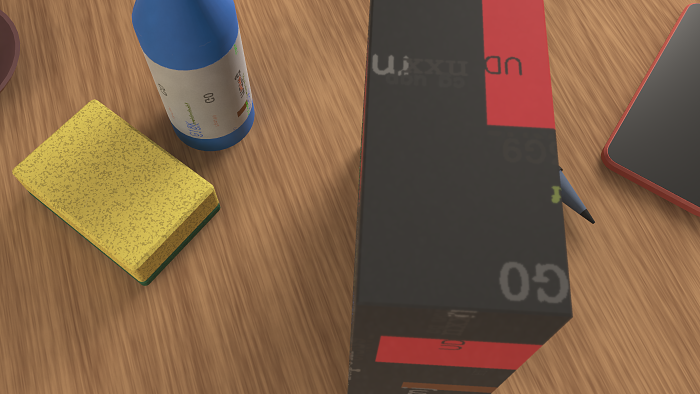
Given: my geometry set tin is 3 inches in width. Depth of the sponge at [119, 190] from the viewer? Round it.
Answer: 15 inches.
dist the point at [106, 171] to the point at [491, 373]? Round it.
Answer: 10 inches.
